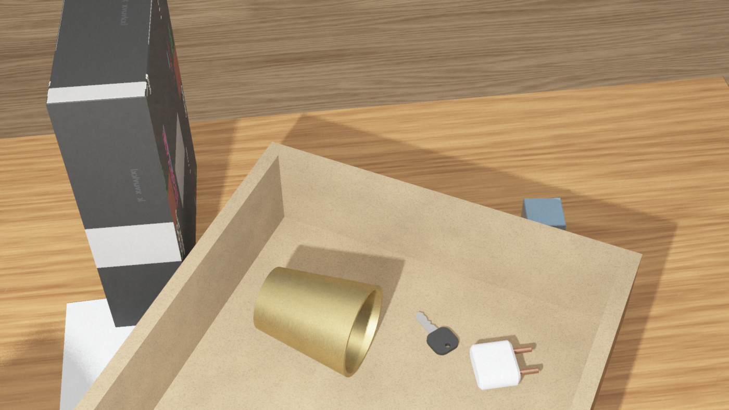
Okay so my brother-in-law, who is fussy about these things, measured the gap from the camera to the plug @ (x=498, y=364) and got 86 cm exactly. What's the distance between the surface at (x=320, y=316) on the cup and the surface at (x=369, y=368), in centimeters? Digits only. 8.2
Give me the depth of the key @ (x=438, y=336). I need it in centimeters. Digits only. 89.9
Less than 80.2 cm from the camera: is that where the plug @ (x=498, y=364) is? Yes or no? No.
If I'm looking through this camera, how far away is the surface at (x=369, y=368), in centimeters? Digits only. 88.1
